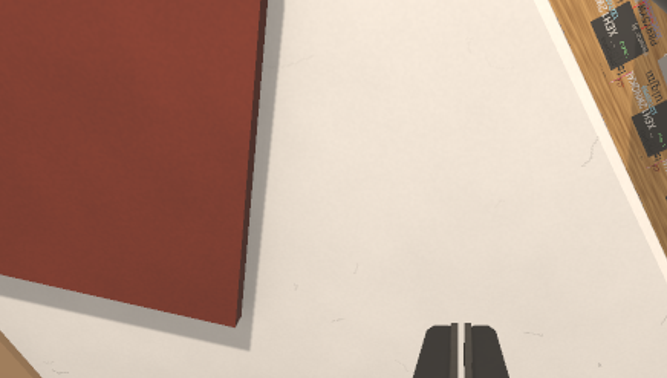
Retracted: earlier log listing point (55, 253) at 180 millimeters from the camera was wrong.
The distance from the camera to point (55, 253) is 137 millimeters.
